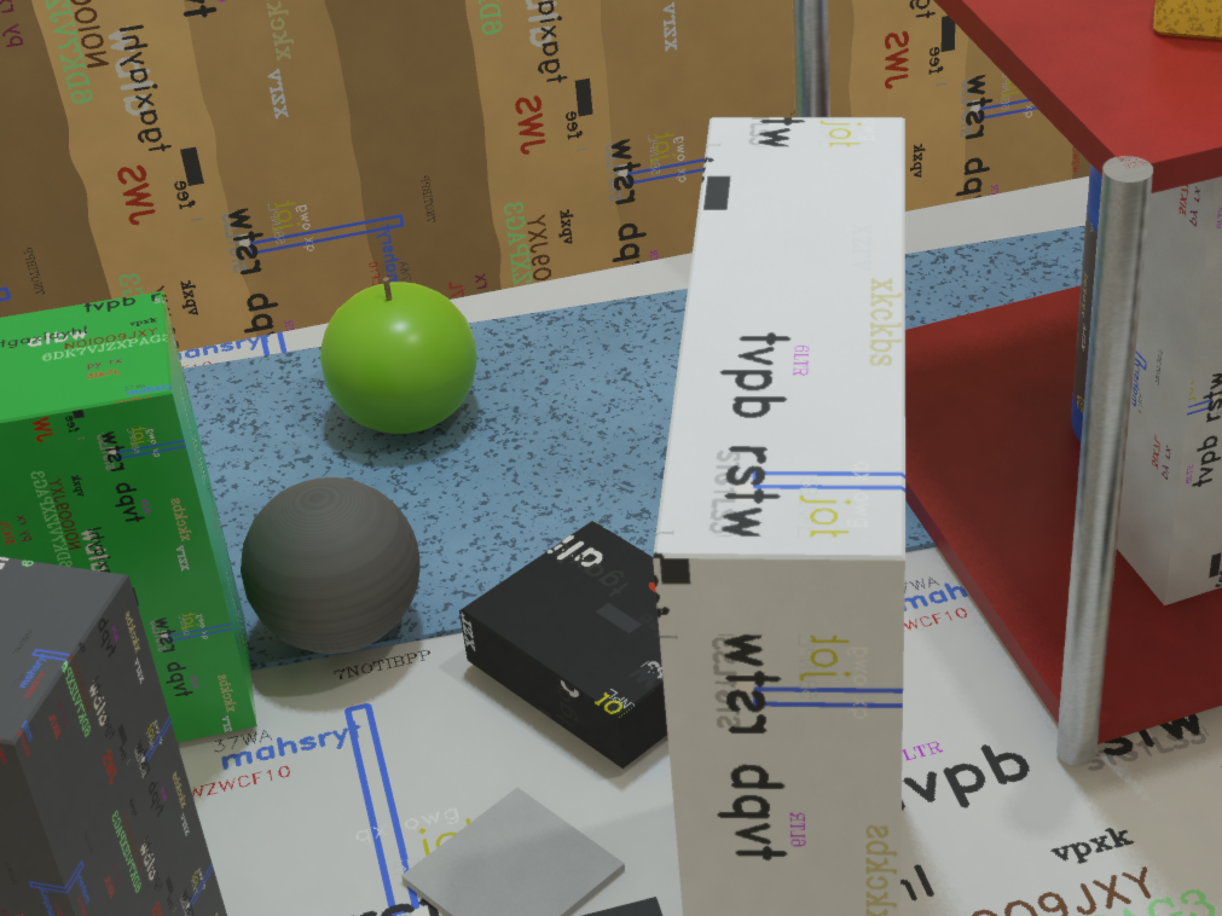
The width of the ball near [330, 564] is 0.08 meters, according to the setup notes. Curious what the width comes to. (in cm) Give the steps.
Physical size = 8.0 cm (given)
No estimate is needed, so the answer is 8.0 cm.
